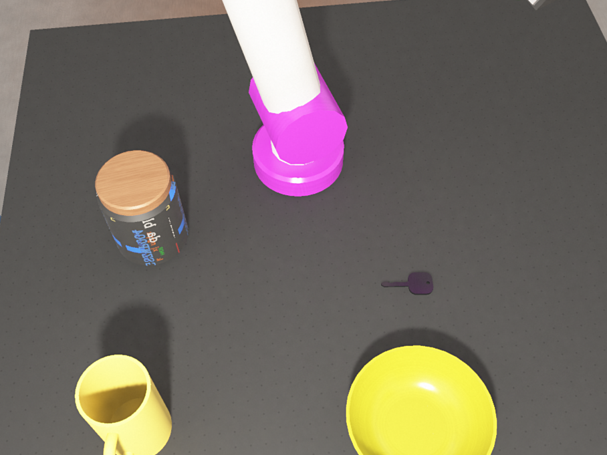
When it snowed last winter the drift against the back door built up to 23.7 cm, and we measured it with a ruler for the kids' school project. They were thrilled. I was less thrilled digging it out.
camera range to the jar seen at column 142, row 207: 71.3 cm.
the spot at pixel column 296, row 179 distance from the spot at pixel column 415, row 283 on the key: 18.7 cm.
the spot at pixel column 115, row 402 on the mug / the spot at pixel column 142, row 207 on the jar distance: 20 cm.
